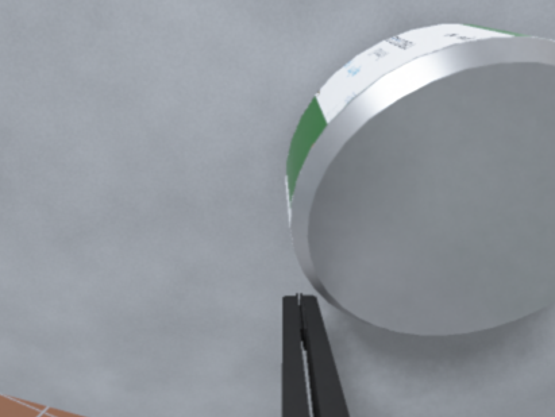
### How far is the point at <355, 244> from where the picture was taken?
about 96 millimeters

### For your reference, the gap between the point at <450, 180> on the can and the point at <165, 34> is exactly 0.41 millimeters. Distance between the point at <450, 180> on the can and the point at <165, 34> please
Roughly 83 millimeters. The 0.41 millimeters figure must have the wrong number or unit.

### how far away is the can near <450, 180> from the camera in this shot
about 87 millimeters

